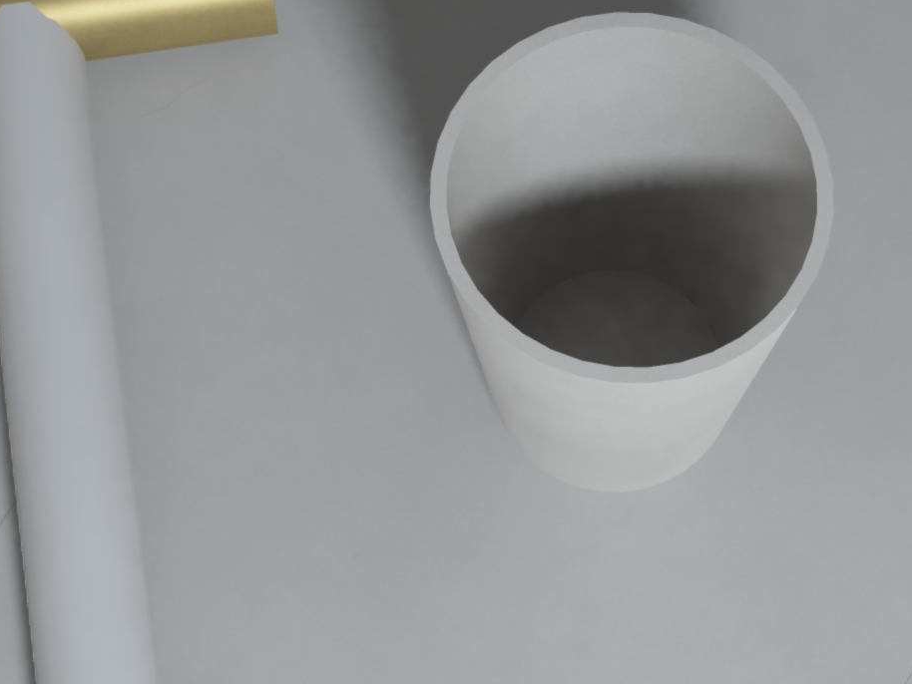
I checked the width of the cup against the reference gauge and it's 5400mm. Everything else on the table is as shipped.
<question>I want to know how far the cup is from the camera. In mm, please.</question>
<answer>633mm</answer>
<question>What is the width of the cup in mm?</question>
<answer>5400mm can't be right. It looks like about 73mm.</answer>
